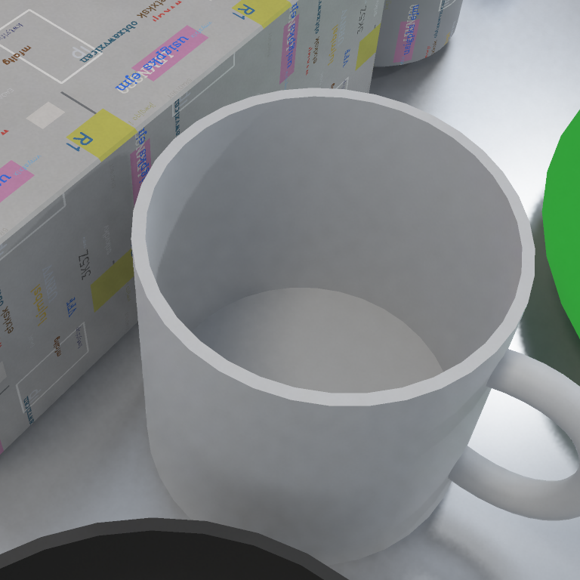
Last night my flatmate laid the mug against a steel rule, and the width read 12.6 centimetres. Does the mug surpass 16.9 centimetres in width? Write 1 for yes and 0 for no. 0
